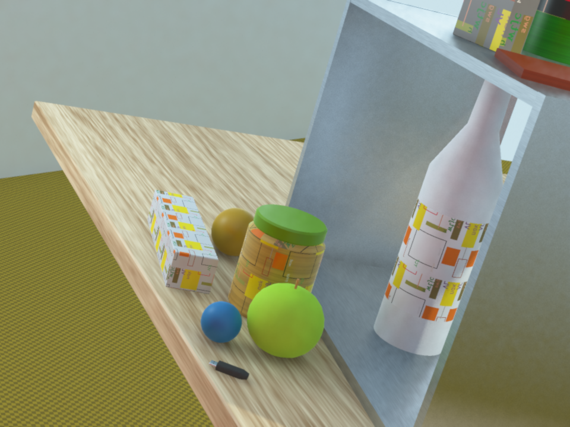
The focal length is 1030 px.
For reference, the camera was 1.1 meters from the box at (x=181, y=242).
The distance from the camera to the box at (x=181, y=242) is 1.1 meters.
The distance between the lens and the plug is 0.93 meters.
